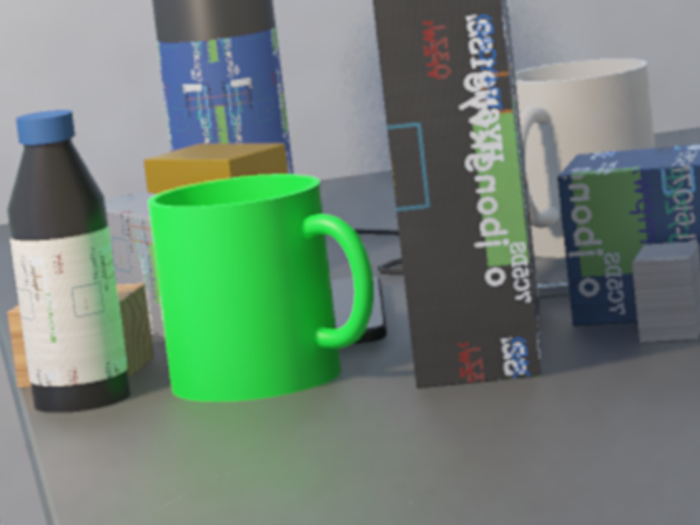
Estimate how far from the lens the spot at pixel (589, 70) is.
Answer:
1.92 m or so.
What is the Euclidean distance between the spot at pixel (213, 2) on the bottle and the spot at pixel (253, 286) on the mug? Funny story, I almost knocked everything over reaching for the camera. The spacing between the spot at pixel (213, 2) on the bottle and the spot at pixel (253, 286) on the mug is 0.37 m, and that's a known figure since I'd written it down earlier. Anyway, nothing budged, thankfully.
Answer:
I get 0.37 m.
